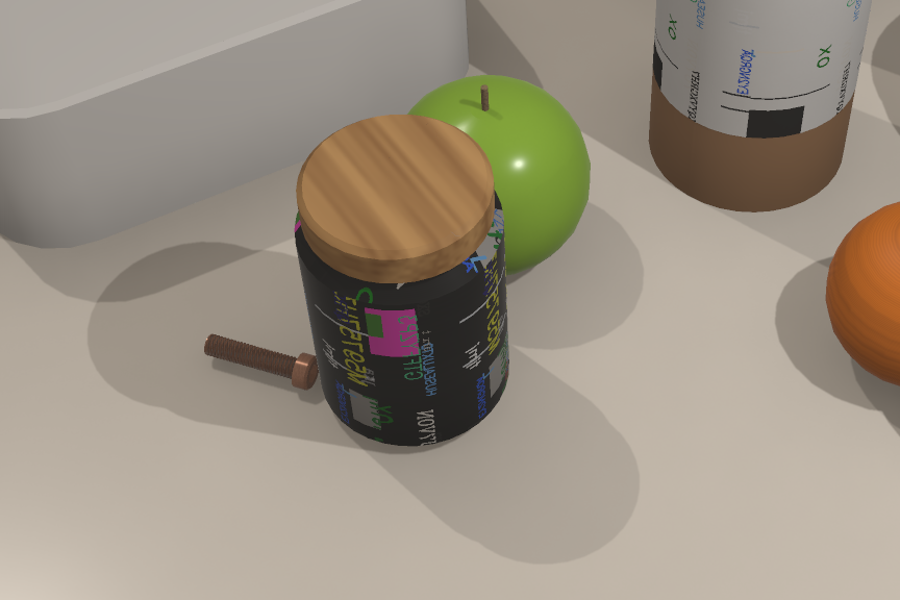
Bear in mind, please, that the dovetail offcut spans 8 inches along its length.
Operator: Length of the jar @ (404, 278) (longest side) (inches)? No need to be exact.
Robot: 4 inches
